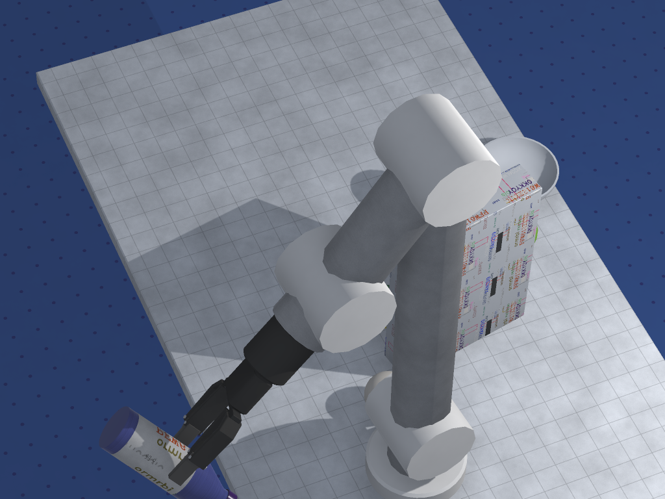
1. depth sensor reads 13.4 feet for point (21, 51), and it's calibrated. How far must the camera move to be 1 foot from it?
That comes to 12.4 feet.
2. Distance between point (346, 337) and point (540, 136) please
It comes to 5.2 feet.
